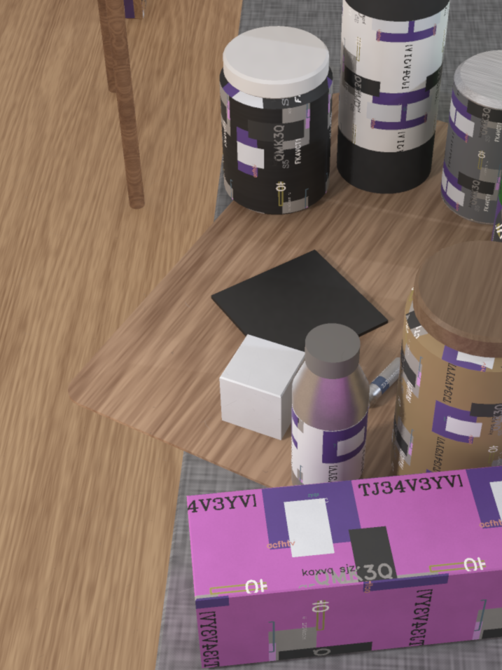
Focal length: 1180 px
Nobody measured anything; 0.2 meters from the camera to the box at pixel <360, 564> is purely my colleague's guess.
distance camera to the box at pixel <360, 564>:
0.6 meters
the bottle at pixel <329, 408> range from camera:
0.65 meters
